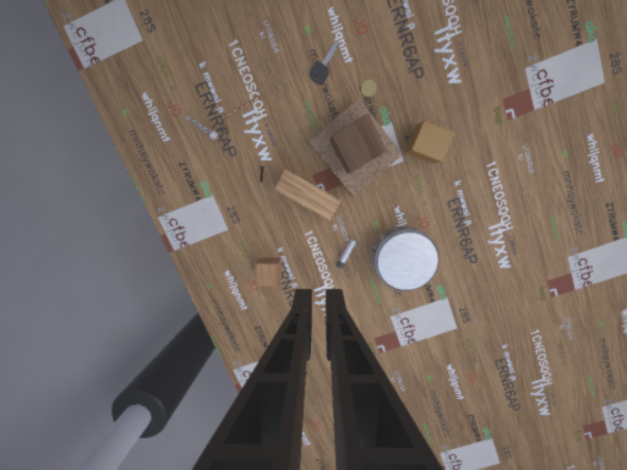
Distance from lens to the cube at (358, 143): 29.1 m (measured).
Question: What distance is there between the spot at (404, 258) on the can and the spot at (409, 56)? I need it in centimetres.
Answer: 25.5 centimetres

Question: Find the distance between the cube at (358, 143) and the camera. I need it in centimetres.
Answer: That 29.1 m doesn't fit this picture. I'd estimate 29.1 centimetres.

